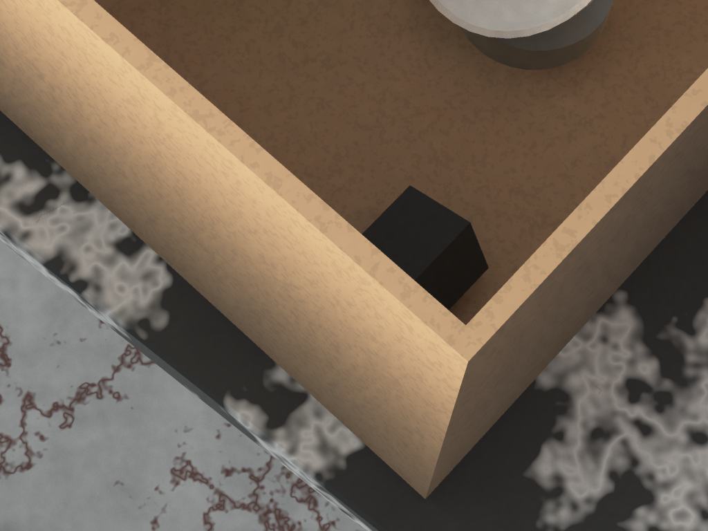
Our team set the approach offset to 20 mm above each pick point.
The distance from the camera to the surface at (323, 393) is 590 mm.
